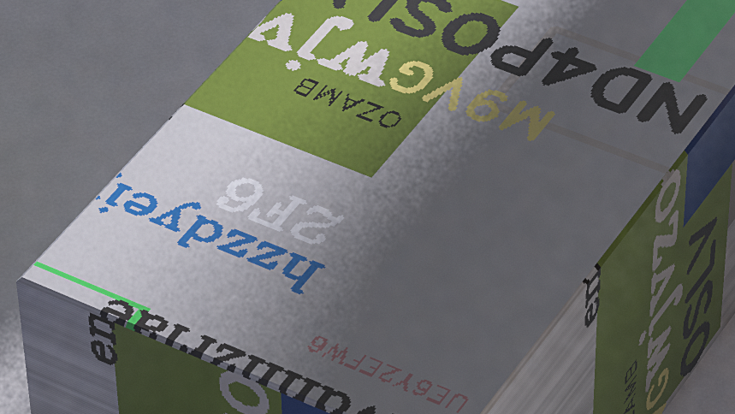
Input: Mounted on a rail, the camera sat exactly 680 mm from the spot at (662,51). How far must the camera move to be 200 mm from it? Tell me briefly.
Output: It works out to 480 mm.
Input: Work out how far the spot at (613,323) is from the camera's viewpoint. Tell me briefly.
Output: The depth is 656 mm.
